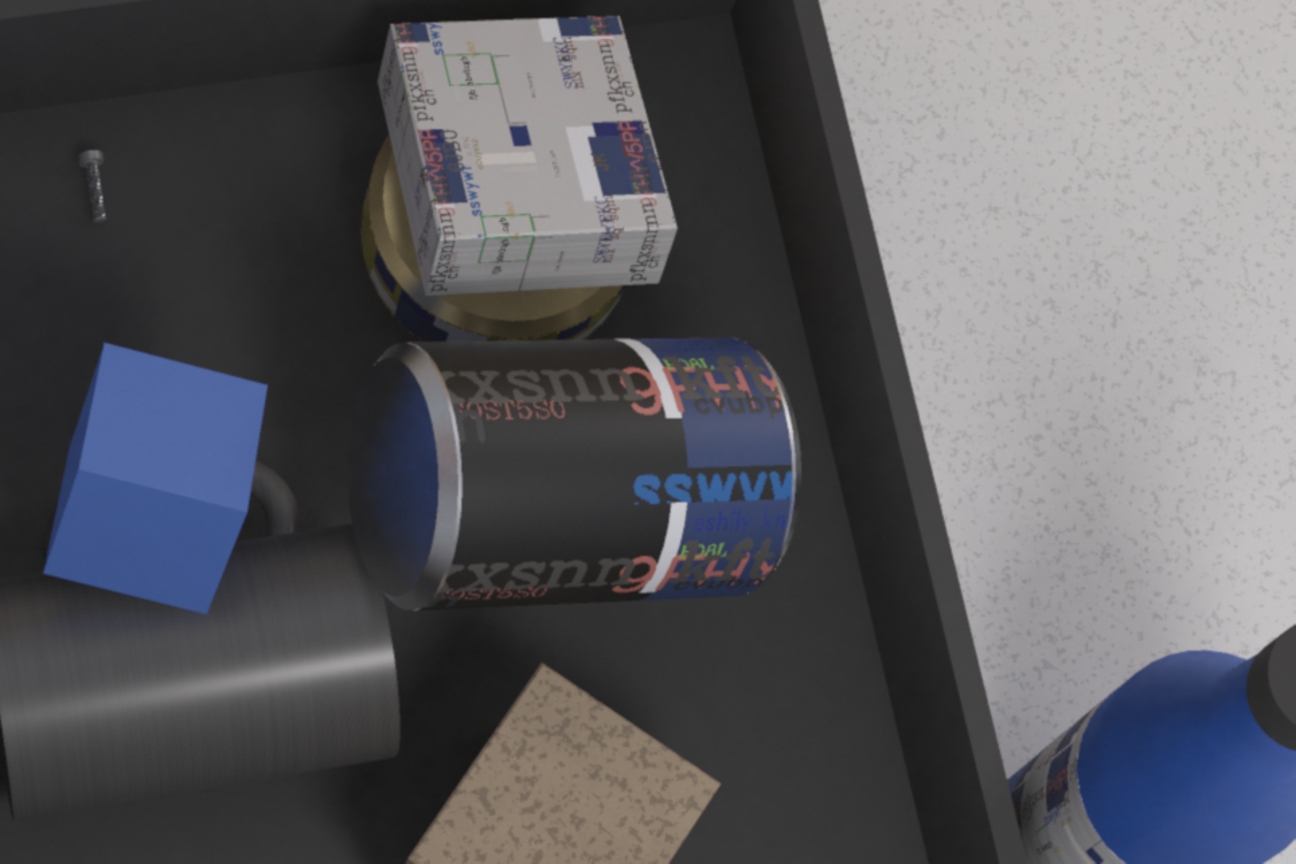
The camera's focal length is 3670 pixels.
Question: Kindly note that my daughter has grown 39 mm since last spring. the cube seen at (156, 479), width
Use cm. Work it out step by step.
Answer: Distance ≈ 99.8 cm
Endpoints: (67, 456), (248, 502)
Span in pixels = √((248 − 67)² + (502 − 456)²) = 187 px
Physical span = distance × span in pixels / focal length = 99.8 × 187 / 3670 = 5.1 cm
